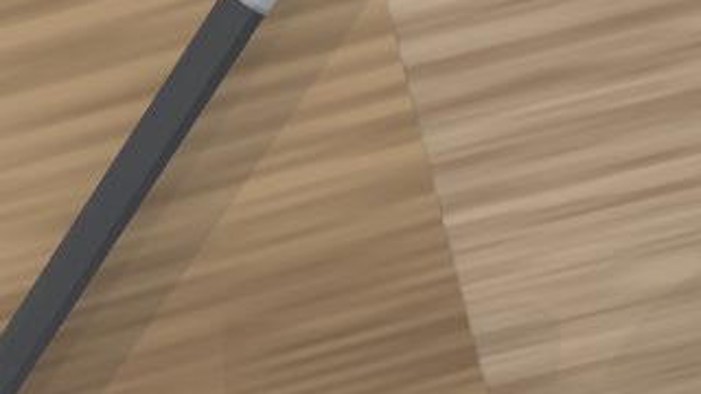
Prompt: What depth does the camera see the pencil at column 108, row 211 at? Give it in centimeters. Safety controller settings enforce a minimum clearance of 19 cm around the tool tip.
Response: 15.9

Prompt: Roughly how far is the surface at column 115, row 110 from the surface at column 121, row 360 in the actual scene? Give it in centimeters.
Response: 4.9

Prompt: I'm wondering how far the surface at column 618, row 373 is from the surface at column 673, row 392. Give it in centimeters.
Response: 1.2

